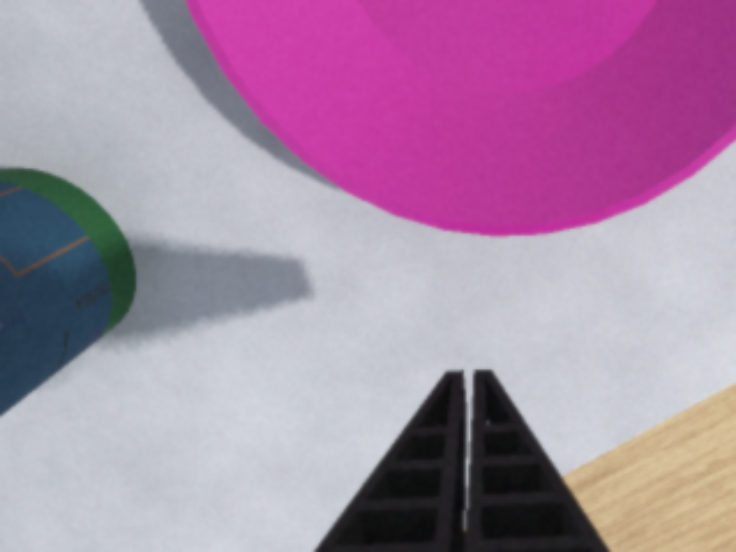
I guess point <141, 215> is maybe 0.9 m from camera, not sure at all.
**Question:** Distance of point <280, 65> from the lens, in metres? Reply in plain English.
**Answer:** I'd estimate 0.19 m.

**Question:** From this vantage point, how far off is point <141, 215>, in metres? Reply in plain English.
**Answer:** It's 0.24 m away.

